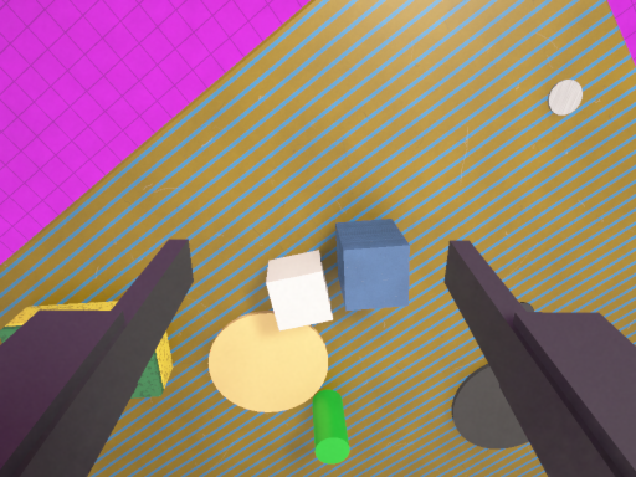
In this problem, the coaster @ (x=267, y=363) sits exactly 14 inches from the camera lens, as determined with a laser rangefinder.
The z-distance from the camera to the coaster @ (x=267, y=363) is 14 inches.
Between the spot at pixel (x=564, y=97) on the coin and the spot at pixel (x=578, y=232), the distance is 4 inches.
